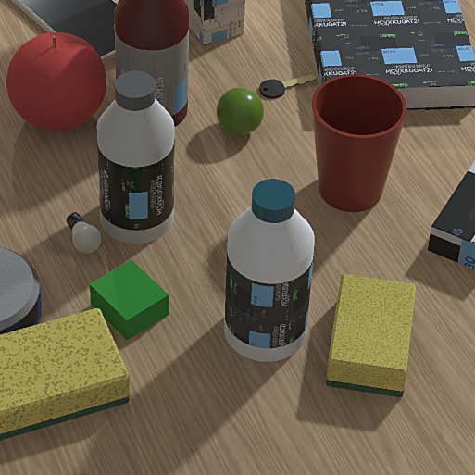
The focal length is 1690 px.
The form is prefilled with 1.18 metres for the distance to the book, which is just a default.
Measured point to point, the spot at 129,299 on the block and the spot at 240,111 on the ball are 0.21 metres apart.
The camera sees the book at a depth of 1.48 metres.
